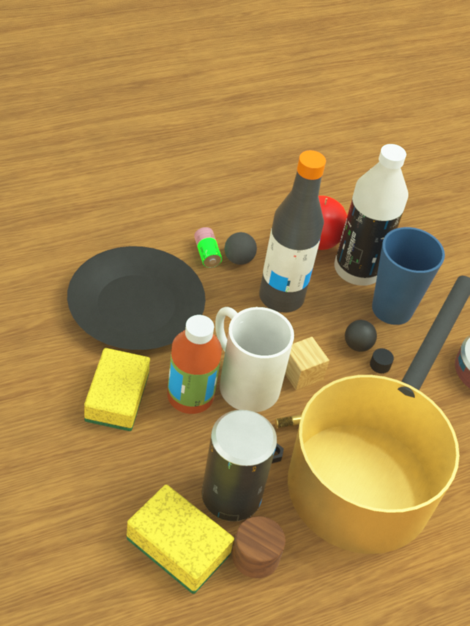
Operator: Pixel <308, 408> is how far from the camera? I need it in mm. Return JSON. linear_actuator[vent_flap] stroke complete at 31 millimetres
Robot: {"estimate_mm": 1057}
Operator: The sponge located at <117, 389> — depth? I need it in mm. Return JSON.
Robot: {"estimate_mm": 1114}
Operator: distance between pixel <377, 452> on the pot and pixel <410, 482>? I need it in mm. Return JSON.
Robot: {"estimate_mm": 51}
